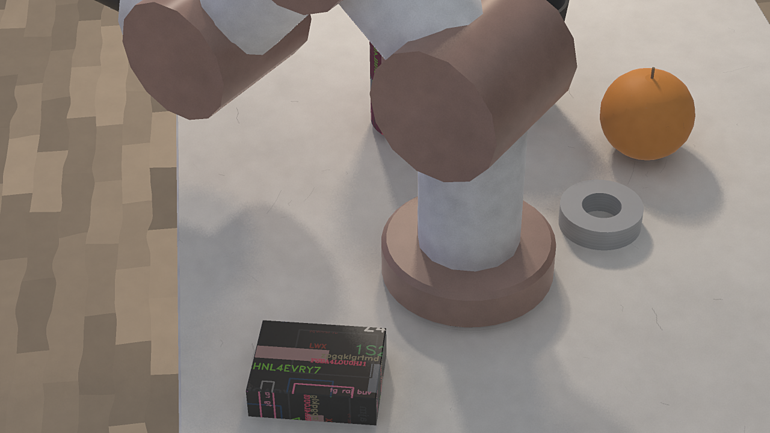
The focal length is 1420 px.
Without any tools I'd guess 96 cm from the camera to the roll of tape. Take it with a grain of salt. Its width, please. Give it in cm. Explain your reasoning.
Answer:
Depth ≈ 113.6 cm
Endpoints: (559, 209), (642, 220)
Apparent size = √((642 - 559)² + (220 - 209)²) = 84 px
Actual size = depth · apparent size / focal length = 113.6 · 84 / 1420 = 6.7 cm
